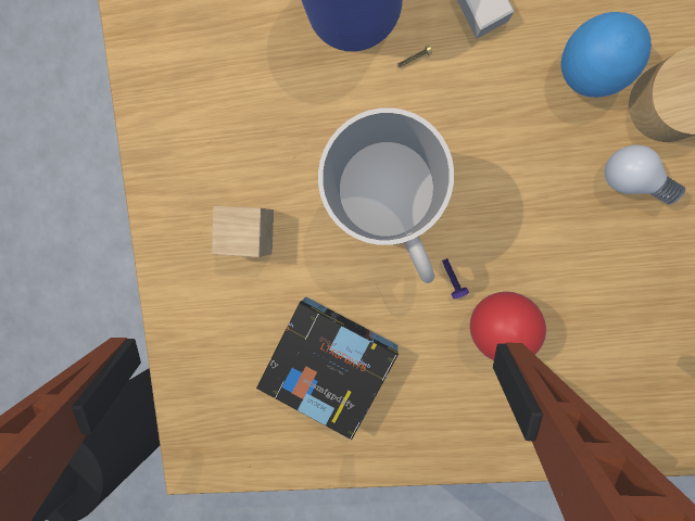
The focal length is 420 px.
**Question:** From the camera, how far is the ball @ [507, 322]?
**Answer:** approx. 310 millimeters

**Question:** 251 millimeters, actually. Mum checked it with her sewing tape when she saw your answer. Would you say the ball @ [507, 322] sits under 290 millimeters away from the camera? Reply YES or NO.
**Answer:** YES

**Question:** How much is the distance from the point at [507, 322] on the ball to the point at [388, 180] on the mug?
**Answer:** approx. 120 millimeters

